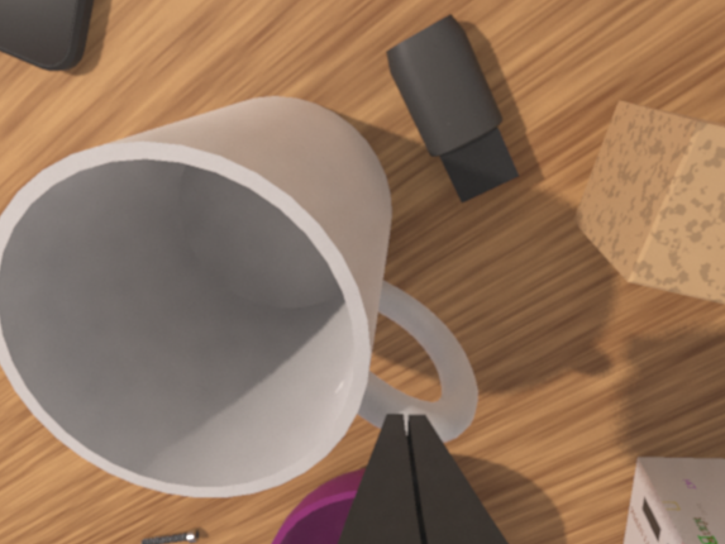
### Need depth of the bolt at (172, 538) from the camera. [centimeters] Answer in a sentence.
Its depth is about 26.3cm.

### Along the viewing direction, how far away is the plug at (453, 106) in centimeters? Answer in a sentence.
It's roughly 16.9cm from the lens.

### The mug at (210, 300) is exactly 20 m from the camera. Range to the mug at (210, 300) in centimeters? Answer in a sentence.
Roughly 19.9cm. The 20 m figure must have the wrong number or unit.

